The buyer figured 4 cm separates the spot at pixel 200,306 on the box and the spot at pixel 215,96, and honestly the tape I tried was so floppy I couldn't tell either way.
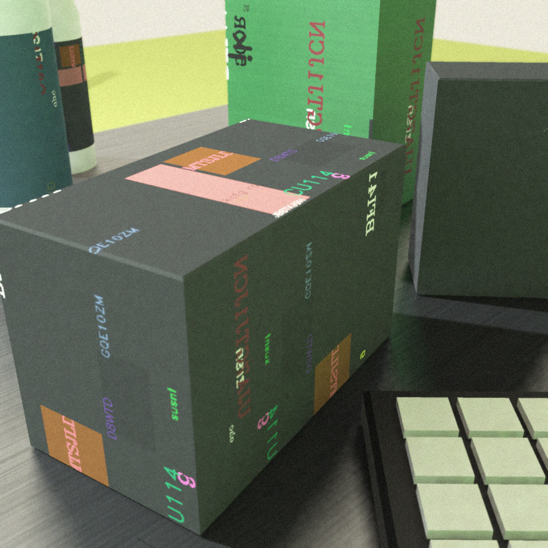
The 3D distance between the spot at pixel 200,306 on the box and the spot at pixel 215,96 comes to 362 cm.
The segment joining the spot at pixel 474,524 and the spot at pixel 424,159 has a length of 17 cm.
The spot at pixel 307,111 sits 38 cm from the camera.
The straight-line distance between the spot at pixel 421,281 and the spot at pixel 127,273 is 18 cm.
